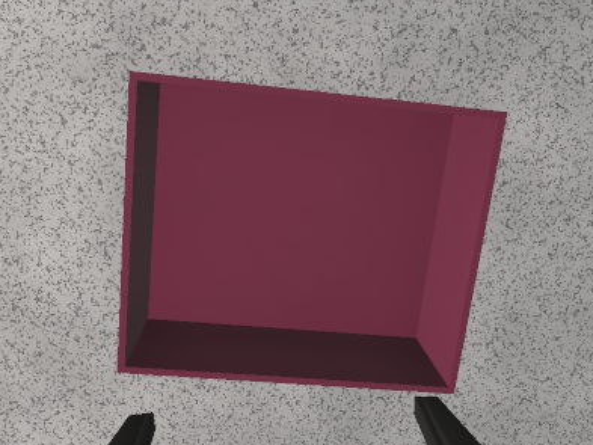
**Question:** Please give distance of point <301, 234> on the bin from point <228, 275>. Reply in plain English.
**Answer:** Looks like 4.8 centimeters.

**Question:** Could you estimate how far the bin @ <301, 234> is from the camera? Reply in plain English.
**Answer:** 29.8 centimeters, roughly.

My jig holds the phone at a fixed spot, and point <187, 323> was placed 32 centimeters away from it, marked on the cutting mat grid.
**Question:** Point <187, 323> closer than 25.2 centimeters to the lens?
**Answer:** no

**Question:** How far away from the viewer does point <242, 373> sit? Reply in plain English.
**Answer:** Depth: 27.1 centimeters.

